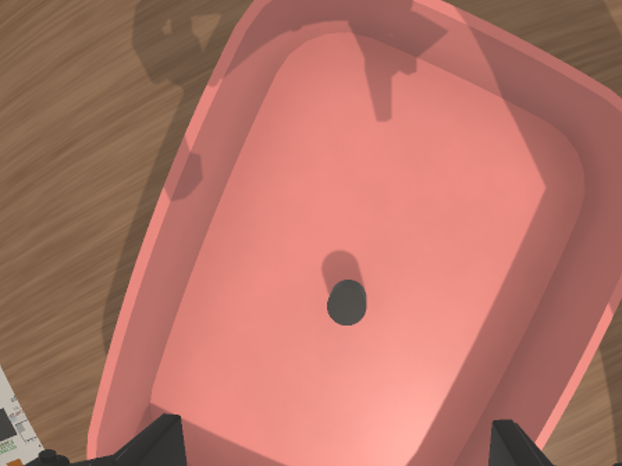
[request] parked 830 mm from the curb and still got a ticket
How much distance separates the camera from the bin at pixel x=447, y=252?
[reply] approximately 285 mm
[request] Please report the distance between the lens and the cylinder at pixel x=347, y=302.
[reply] approximately 267 mm
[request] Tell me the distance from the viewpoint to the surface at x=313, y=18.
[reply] approximately 255 mm
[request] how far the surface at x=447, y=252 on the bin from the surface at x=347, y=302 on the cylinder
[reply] approximately 68 mm
